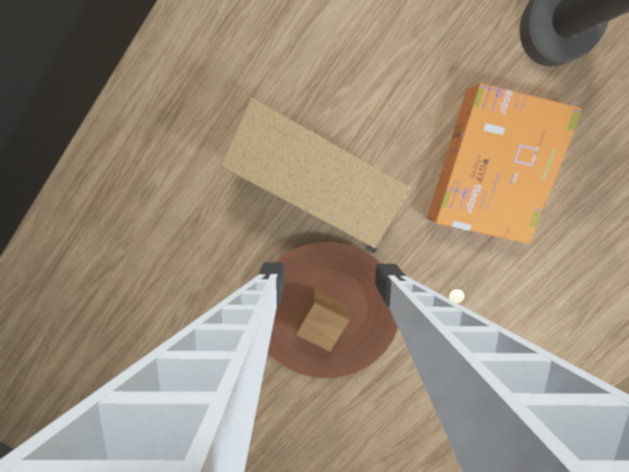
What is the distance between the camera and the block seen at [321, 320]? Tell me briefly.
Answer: Somewhere near 15.2 in.
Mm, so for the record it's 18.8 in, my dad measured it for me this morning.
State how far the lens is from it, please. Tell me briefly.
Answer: Depth: 18.8 in.
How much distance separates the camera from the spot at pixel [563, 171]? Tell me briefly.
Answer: 19.4 in from the camera.
